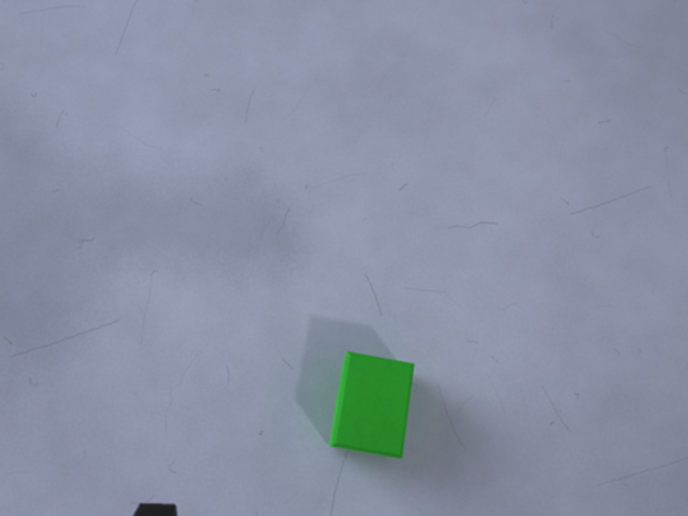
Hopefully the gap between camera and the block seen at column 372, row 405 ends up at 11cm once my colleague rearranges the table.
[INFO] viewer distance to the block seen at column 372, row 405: 18.3cm
